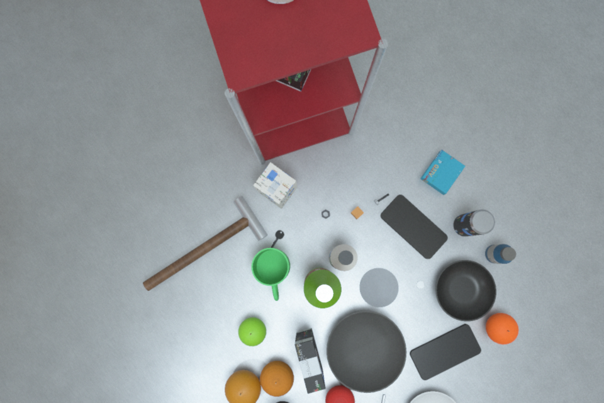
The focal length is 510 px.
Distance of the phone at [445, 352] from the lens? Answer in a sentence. The camera sees the phone at [445, 352] at a depth of 1.182 m.
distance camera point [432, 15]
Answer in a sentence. In camera coordinates, point [432, 15] has a depth of 1.275 m.
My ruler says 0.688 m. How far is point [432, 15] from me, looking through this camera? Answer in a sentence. Measured from the camera, point [432, 15] is 0.688 m away.
